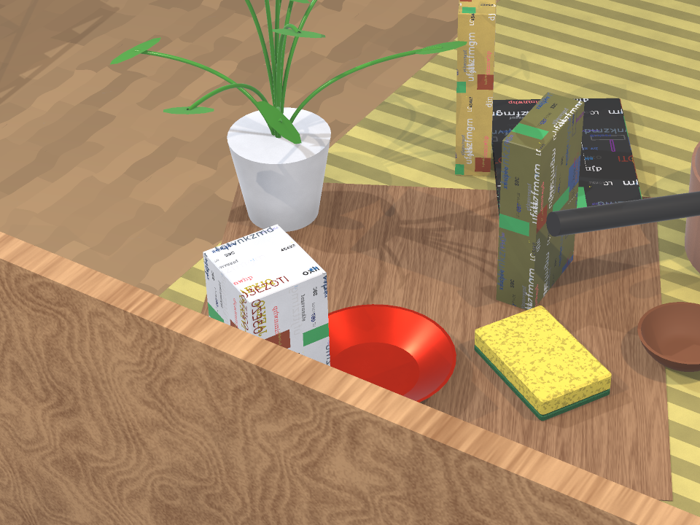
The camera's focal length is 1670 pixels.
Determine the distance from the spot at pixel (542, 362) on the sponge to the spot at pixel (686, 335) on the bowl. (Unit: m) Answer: Just about 0.15 m.
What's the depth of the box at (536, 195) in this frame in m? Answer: Close to 1.46 m.
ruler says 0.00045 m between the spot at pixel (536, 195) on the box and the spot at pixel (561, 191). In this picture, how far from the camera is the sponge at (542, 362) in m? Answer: It's 1.45 m away.
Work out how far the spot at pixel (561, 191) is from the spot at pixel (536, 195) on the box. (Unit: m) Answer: About 0.06 m, going by the photo. Is 0.00045 m a typo?
